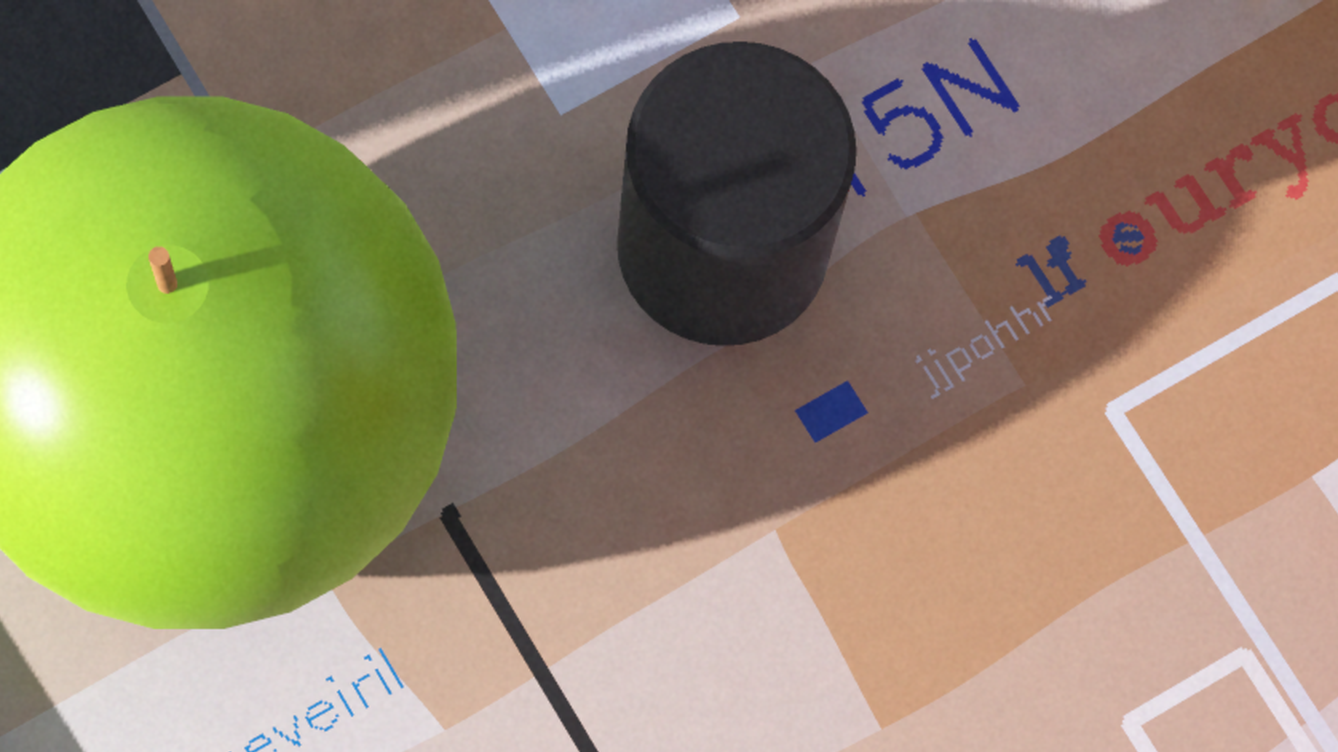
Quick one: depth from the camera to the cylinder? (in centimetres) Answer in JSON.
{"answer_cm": 42.9}

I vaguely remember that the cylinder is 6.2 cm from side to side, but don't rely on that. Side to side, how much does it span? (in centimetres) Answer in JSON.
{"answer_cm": 2.9}

